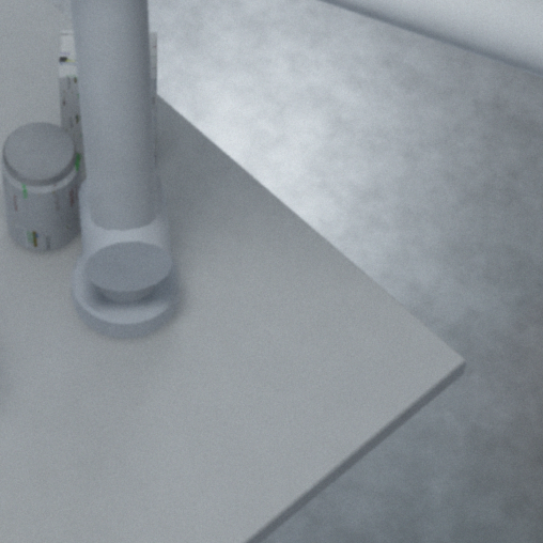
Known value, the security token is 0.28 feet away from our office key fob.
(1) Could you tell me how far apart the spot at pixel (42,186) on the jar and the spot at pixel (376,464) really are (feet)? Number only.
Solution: 2.9
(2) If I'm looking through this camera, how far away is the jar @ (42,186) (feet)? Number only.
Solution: 6.5
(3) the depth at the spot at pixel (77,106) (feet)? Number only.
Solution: 6.7
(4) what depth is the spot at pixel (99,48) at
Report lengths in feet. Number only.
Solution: 5.5
